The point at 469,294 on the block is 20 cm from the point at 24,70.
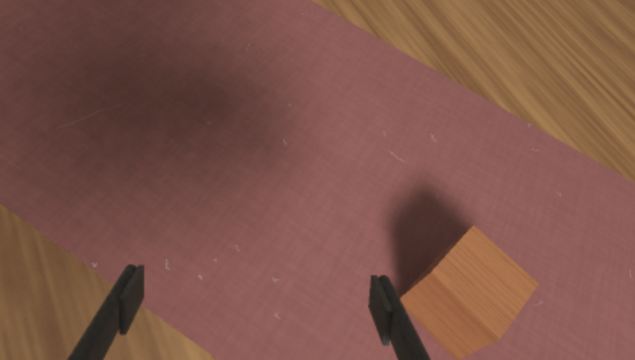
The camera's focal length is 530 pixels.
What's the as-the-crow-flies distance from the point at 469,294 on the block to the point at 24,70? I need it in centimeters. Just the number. 20
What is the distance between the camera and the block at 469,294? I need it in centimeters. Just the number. 19.1
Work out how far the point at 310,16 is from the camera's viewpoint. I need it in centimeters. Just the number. 28.8
